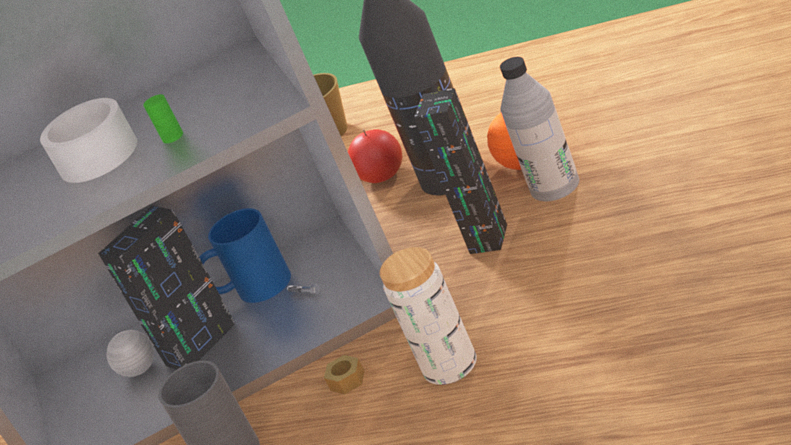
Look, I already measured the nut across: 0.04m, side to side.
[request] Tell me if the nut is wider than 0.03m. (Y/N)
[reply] Y
